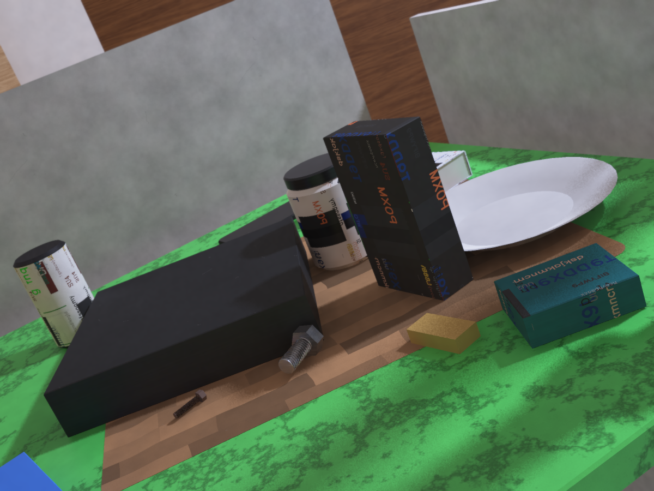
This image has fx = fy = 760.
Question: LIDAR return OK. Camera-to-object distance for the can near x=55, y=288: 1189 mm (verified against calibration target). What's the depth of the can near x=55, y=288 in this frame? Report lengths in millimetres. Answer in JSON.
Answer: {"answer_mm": 1189}

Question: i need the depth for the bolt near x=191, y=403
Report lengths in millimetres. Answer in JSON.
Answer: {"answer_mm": 880}

